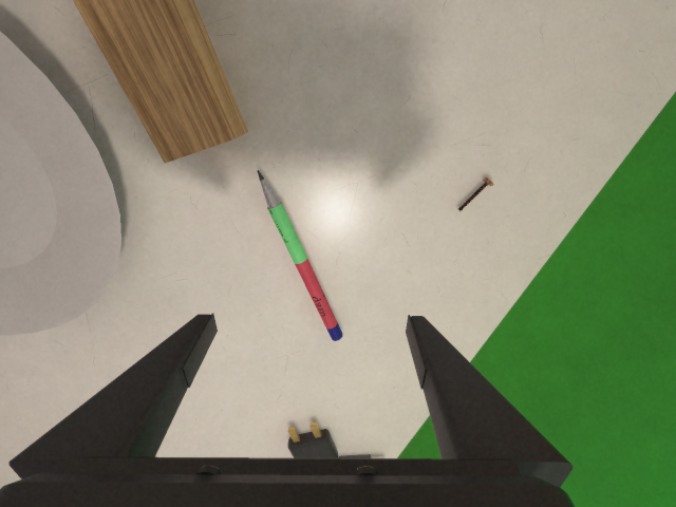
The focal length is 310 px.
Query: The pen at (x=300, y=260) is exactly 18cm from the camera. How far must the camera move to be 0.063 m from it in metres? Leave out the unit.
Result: 0.117
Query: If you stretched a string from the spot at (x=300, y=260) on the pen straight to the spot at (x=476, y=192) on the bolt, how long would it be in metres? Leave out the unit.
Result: 0.106
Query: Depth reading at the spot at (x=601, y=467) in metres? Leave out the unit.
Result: 0.378
